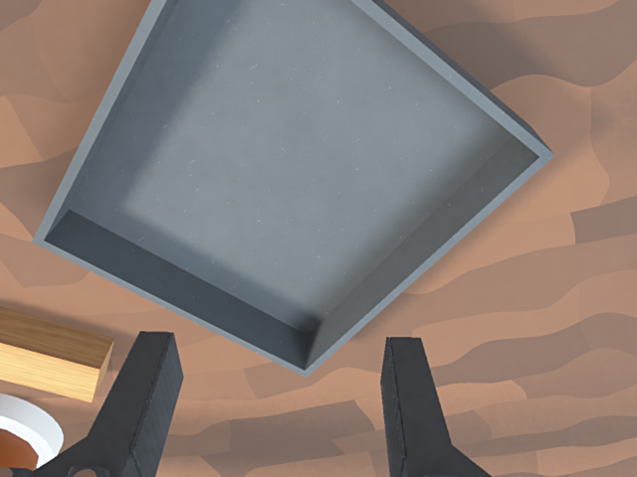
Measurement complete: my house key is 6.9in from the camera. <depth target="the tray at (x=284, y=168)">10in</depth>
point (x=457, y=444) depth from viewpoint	15.5in
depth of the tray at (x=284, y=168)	10in
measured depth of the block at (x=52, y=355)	12in
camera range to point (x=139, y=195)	10.4in
